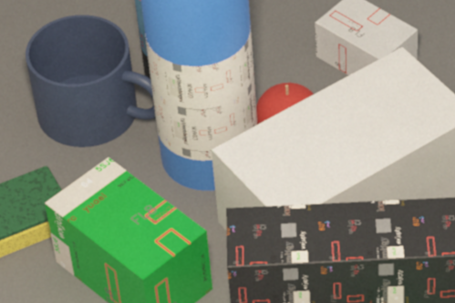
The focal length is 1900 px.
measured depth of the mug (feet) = 5.8
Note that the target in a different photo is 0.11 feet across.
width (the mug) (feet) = 0.3
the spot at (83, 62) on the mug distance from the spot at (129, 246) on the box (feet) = 0.9
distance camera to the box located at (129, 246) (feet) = 5.1
